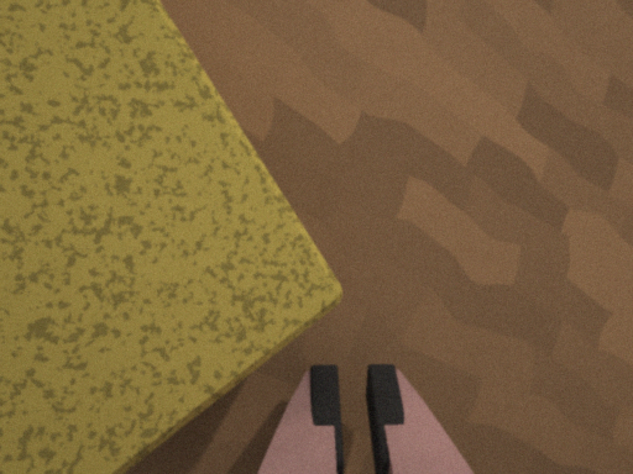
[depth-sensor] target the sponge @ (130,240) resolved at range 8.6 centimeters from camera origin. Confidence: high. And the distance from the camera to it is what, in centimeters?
8.6
